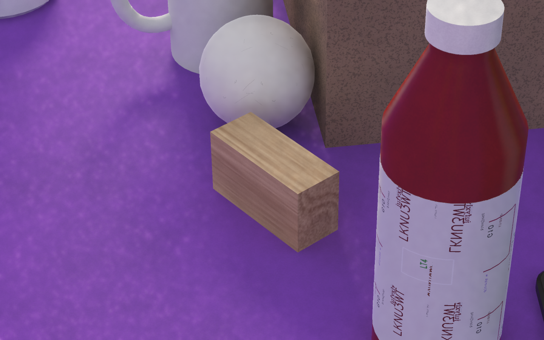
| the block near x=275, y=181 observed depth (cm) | 65.2 |
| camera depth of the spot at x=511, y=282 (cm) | 64.3 |
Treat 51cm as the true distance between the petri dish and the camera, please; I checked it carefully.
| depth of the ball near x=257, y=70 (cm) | 70.4 |
